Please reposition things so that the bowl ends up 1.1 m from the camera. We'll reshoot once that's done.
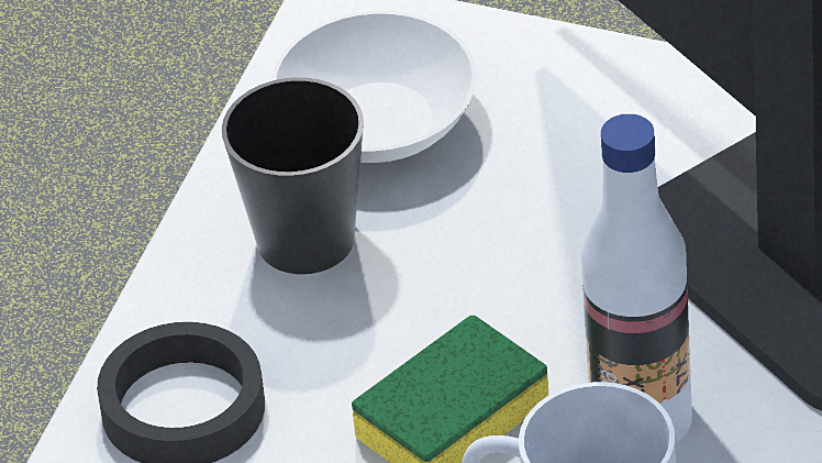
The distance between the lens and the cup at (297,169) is 3 m.
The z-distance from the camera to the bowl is 3.1 m.
